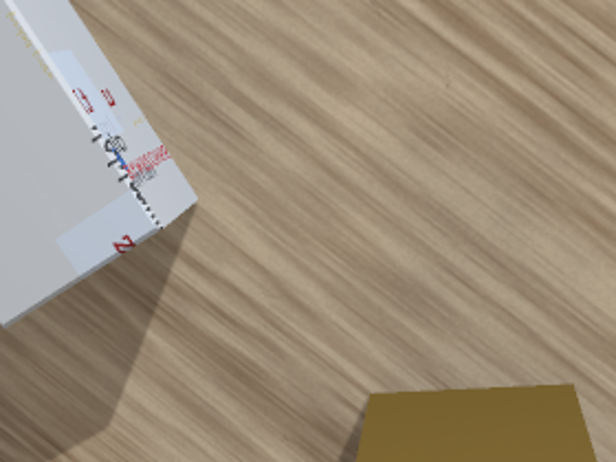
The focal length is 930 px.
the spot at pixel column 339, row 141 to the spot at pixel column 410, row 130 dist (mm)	12
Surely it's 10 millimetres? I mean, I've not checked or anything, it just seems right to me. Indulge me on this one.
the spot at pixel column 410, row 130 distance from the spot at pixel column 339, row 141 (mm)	12
